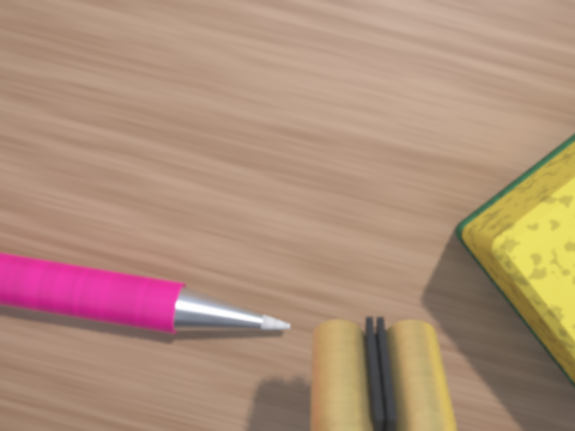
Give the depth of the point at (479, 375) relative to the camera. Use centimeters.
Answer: approximately 15.3 cm
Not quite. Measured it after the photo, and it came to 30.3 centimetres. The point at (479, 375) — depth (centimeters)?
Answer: 30.3 cm
